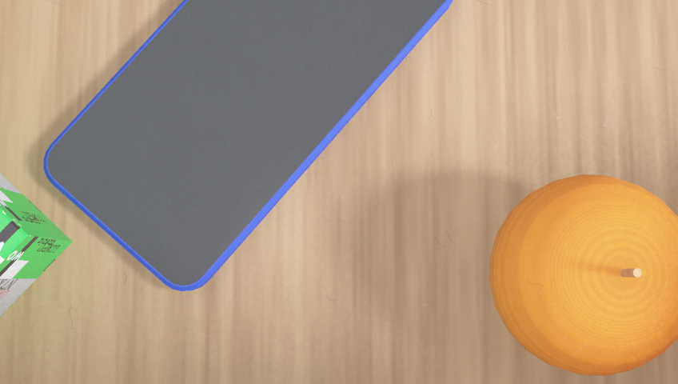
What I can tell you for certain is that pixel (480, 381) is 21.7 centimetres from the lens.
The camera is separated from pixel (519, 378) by 21.7 centimetres.
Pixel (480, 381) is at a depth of 21.7 centimetres.
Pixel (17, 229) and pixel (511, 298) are 11.8 centimetres apart.
